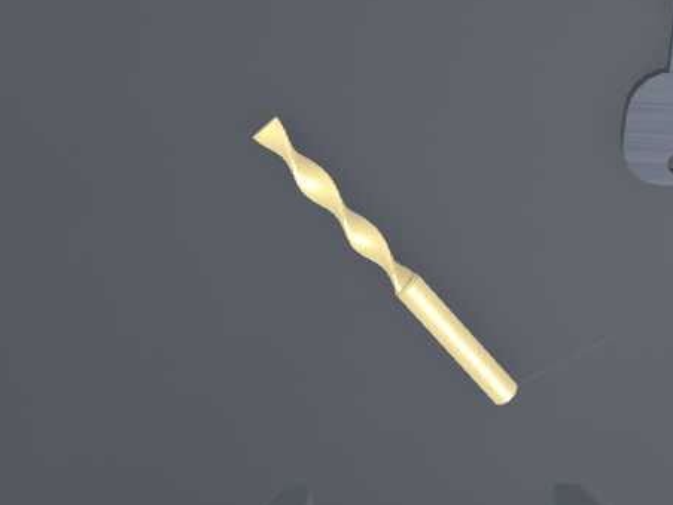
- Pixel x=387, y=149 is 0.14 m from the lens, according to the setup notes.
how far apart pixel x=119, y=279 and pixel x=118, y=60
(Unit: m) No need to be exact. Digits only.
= 0.03
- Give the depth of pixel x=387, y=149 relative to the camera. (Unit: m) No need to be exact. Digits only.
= 0.14
